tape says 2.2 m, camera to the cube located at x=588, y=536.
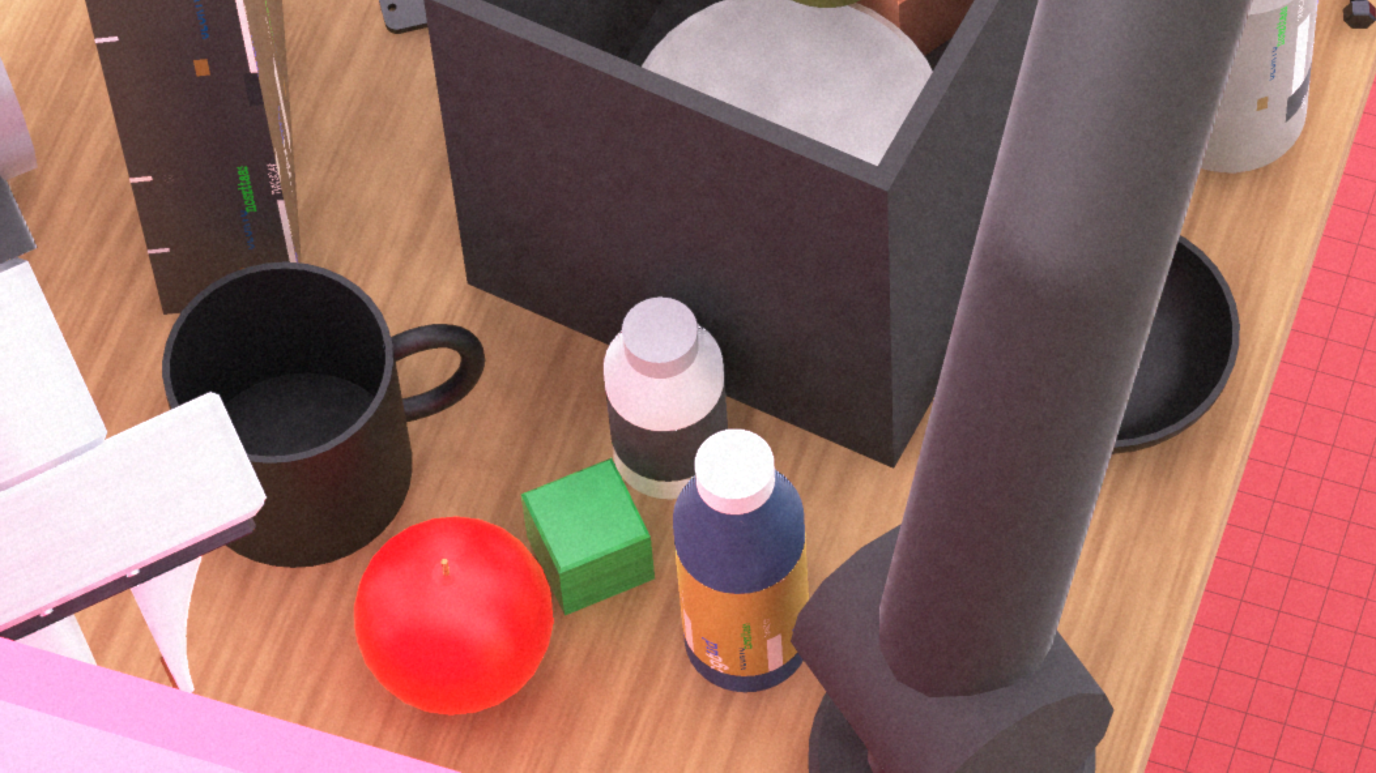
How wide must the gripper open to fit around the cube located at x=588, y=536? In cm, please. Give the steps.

Distance = 220.0 cm (from the question)
Edges: (538, 557), (639, 515)
Size in the image = sqrt((639 - 538)**2 + (557 - 515)**2) = 109 px
Focal length ~ 5530 px
Real size = distance * size in the image / focal length = 220.0 * 109 / 5530 = 4.3 cm
